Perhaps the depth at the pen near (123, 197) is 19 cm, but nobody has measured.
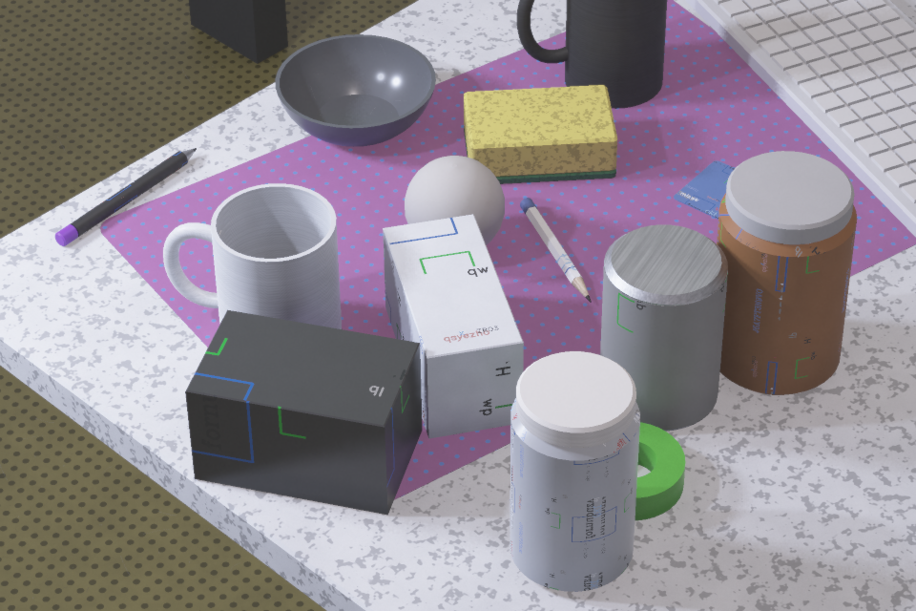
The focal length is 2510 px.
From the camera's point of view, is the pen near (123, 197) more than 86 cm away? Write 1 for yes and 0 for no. 1
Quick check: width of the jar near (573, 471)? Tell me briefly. Maybe 7 cm.
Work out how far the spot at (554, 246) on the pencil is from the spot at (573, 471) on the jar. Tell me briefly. roughly 32 cm
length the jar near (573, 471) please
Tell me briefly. Around 14 cm long.
